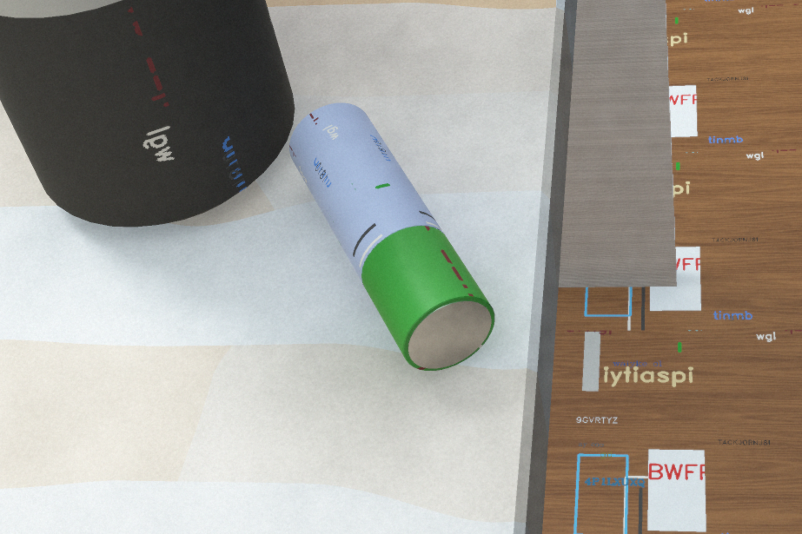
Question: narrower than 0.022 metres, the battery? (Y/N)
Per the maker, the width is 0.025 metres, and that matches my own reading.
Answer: N

